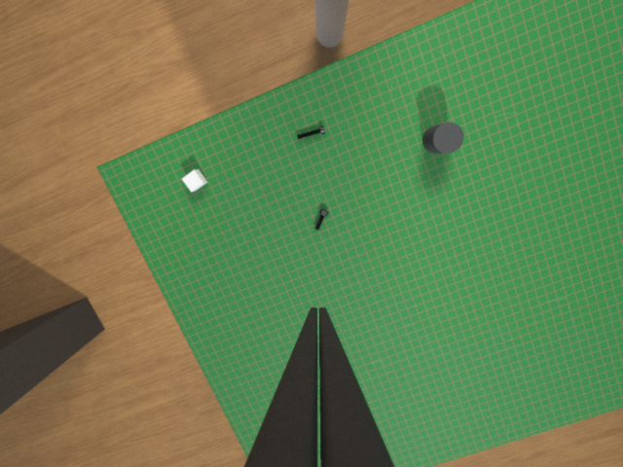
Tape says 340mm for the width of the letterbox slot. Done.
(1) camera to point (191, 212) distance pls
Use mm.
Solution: That's 443mm.
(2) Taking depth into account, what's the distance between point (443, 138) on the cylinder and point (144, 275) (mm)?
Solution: My estimate is 1342mm.
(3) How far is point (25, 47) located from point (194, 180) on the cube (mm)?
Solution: ~1331mm
